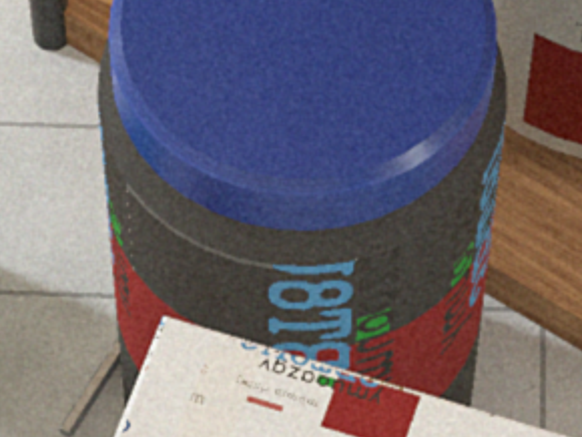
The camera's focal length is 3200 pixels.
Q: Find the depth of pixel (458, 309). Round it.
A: approximately 57 centimetres
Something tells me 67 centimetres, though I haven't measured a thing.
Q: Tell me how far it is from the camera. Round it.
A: approximately 57 centimetres
